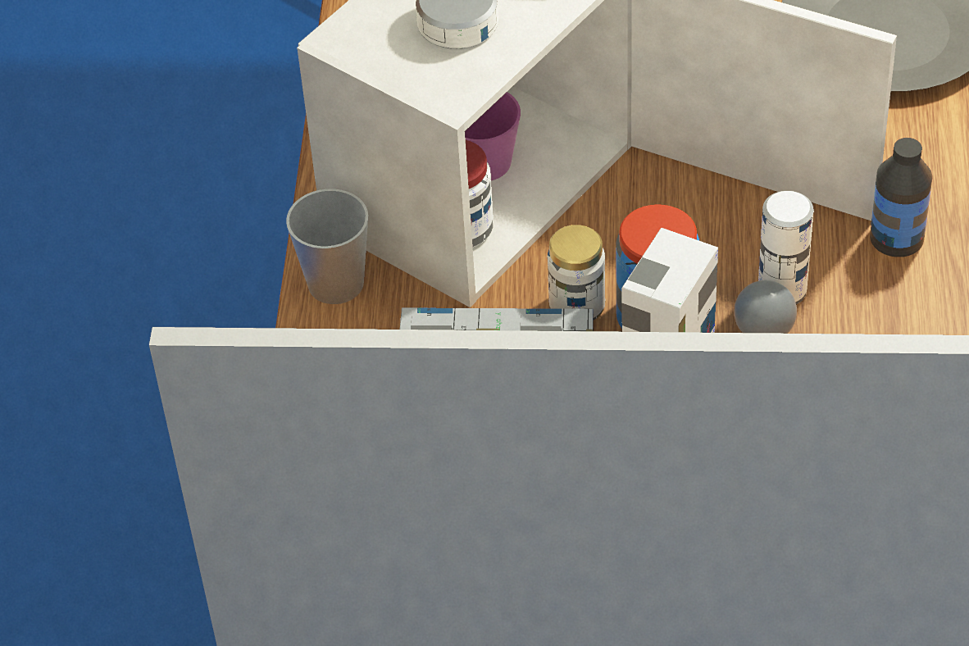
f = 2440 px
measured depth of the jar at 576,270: 2.57 m.
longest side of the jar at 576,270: 0.09 m.
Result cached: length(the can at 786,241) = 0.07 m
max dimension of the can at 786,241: 0.07 m.
